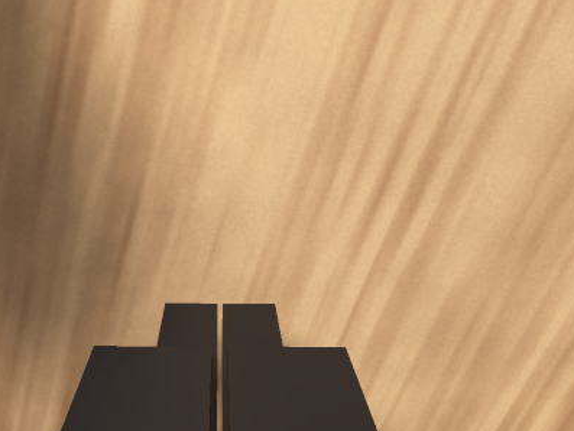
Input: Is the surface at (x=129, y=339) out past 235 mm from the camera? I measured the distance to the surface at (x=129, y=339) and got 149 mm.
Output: No.
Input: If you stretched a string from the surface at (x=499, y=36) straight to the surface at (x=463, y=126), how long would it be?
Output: 20 mm.
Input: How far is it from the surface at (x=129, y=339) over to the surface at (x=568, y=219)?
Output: 112 mm.
